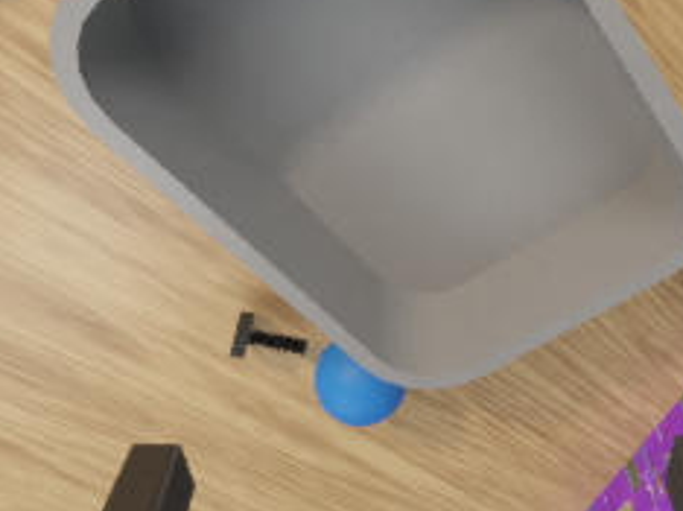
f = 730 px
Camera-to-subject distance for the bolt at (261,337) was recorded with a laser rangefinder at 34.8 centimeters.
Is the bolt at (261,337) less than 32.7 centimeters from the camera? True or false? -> False
